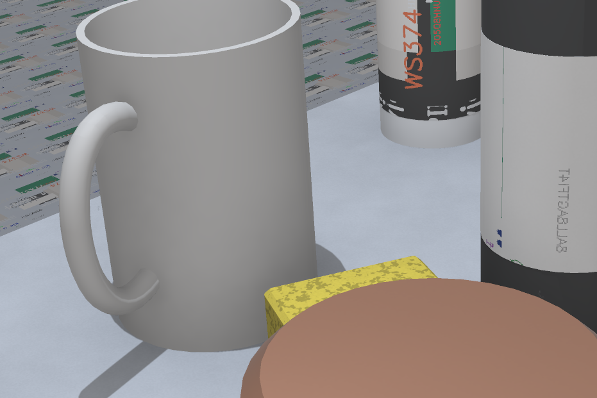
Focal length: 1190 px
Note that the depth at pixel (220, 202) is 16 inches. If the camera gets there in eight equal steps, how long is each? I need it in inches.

2 inches

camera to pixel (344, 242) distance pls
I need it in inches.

19.7 inches

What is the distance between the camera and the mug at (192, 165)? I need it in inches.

15.7 inches

